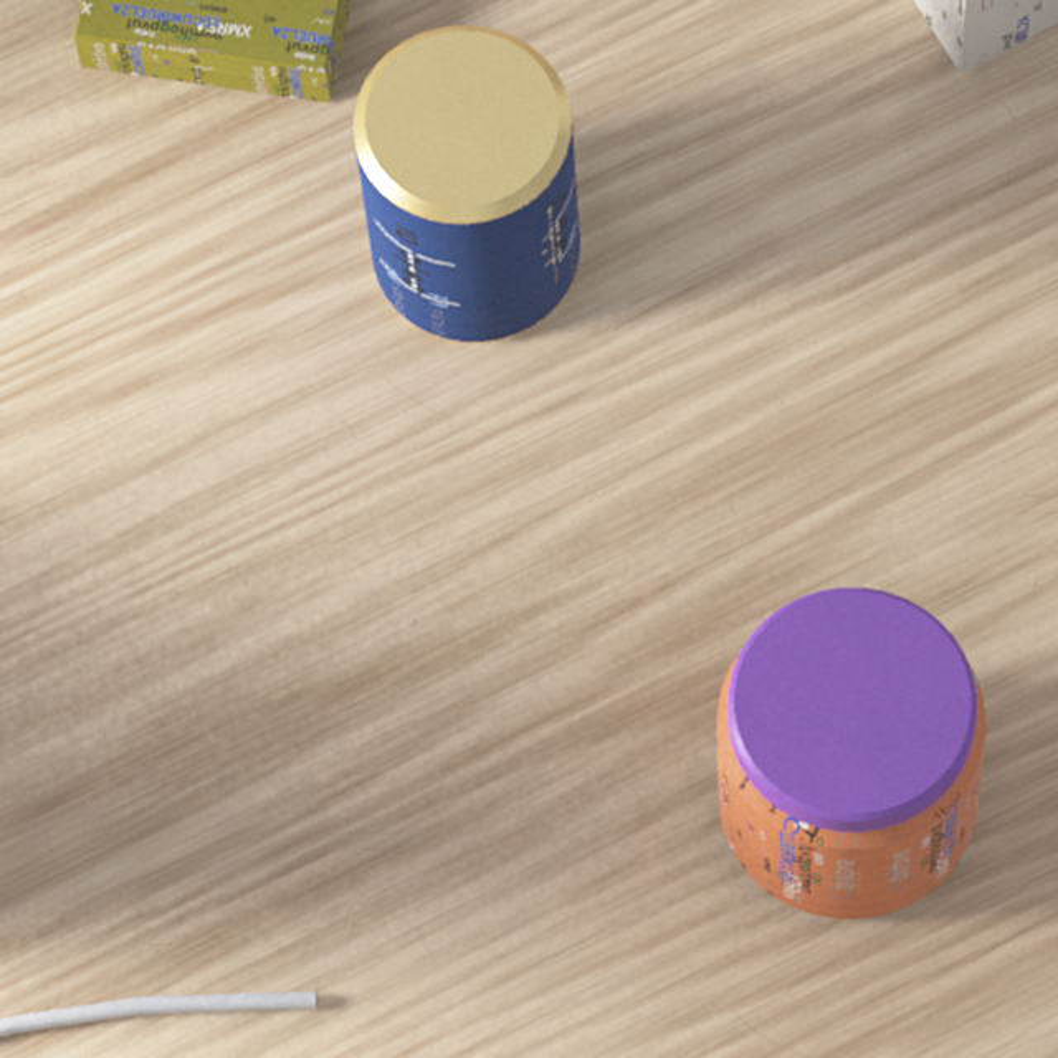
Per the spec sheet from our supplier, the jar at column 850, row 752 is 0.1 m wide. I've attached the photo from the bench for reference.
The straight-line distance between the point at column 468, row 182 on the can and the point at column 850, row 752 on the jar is 0.3 m.
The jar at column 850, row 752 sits 2.2 m from the camera.
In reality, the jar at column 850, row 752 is 0.1 m wide.
